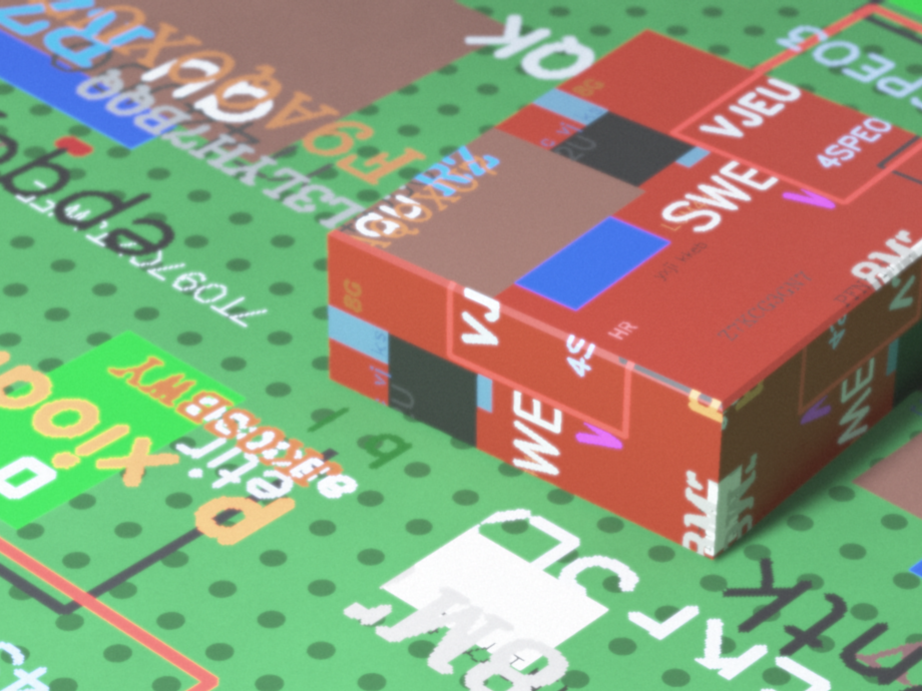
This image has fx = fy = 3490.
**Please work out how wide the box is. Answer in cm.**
8.2 centimeters

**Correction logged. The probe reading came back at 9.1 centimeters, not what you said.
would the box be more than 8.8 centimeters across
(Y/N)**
Y

